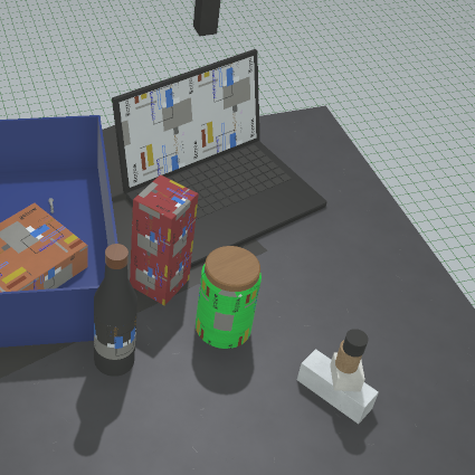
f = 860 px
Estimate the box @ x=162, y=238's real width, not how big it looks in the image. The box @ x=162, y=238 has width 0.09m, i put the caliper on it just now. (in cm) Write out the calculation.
Physical size ~ 9.0 cm (as stated)
So the width is 9.0 cm.
